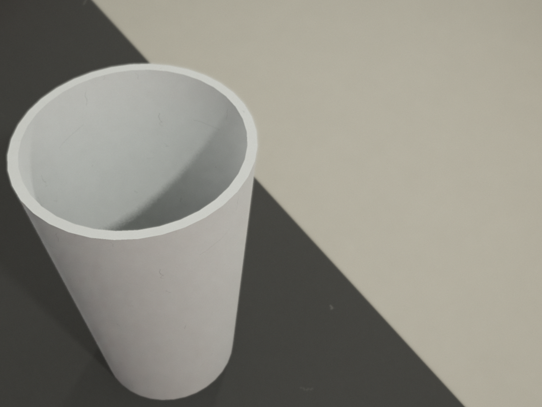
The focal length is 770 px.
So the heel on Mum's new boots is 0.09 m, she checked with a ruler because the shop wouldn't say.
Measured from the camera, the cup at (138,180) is 0.28 m away.
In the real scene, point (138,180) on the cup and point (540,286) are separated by 0.969 m, point to point.
